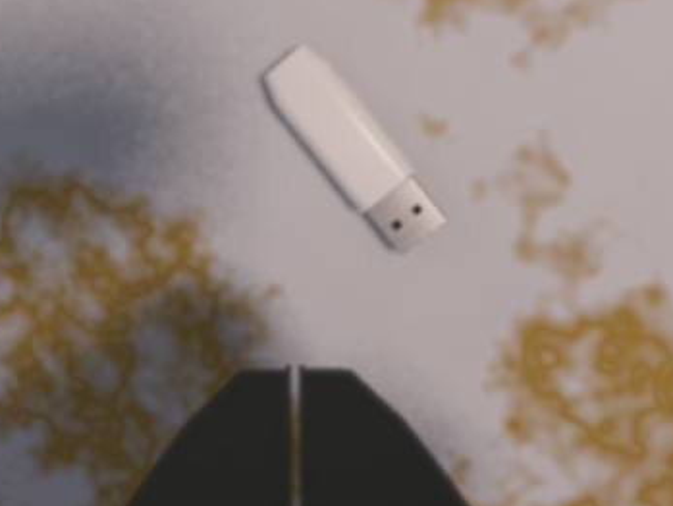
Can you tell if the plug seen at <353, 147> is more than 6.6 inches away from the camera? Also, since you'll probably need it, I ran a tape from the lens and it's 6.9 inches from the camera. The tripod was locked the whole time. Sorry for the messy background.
Yes.
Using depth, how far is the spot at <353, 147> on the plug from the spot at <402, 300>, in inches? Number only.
1.5
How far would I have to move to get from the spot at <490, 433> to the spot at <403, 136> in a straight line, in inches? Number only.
2.9
